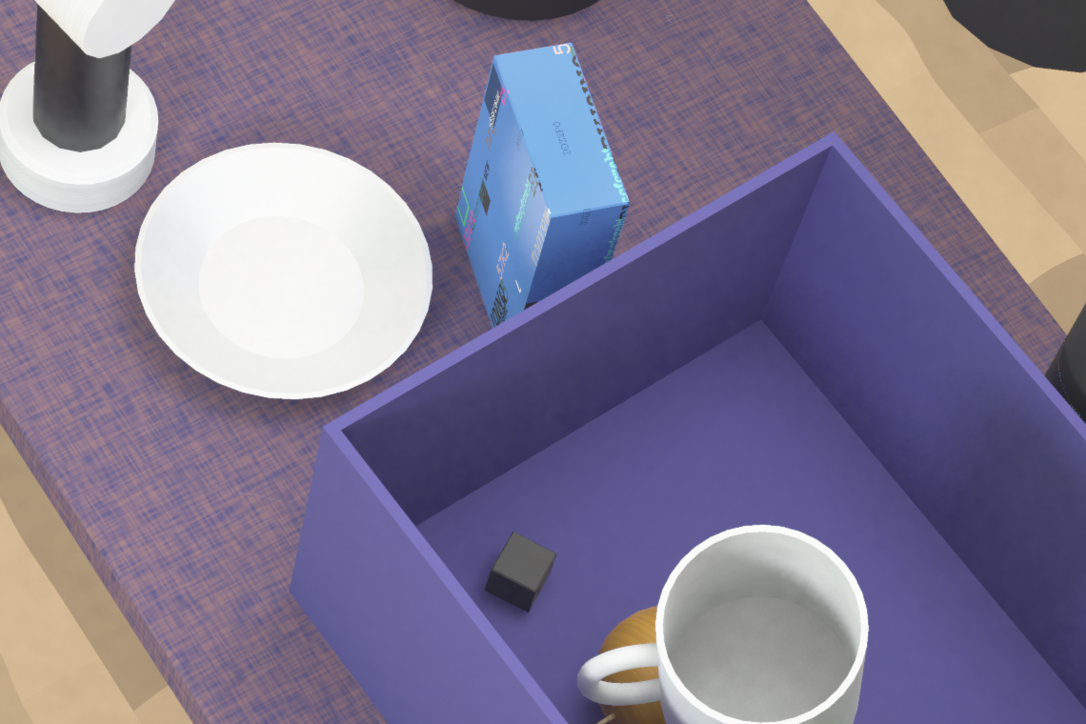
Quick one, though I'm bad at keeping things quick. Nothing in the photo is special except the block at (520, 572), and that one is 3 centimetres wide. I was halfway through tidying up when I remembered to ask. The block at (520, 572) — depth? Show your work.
Actual span ~ 3.0 cm (from the question)
Edges: (496, 559), (543, 583)
Apparent span = sqrt((543 - 496)**2 + (583 - 559)**2) = 53 px
Focal length ~ 3500 px
Depth = focal length * actual span / apparent span = 3500 * 3.0 / 53 = 198.1 cm
